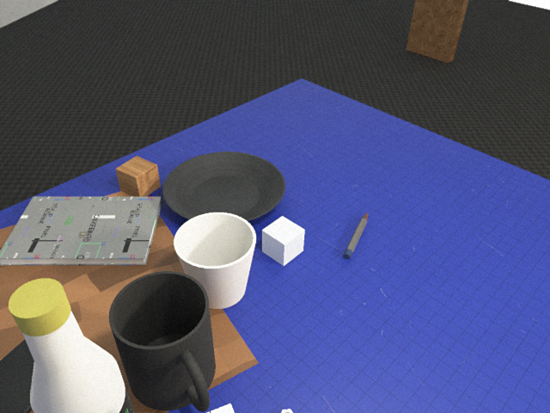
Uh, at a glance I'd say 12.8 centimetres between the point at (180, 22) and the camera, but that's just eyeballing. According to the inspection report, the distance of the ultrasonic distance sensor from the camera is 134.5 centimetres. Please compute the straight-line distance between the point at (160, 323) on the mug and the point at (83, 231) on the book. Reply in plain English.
In the real scene, the point at (160, 323) on the mug and the point at (83, 231) on the book are separated by 21 centimetres, point to point.

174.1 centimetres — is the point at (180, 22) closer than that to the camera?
Nope

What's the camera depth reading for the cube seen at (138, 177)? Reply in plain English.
Relative to the camera, the cube seen at (138, 177) sits at a depth of 69.6 centimetres.

